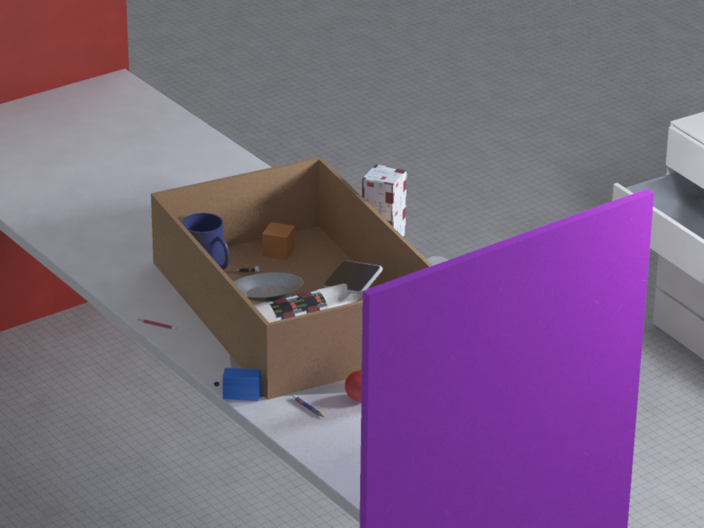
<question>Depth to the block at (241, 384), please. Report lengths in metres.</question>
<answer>4.81 m</answer>
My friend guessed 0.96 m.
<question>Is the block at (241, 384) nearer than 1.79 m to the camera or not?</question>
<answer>no</answer>
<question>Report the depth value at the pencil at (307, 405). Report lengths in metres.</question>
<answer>4.8 m</answer>
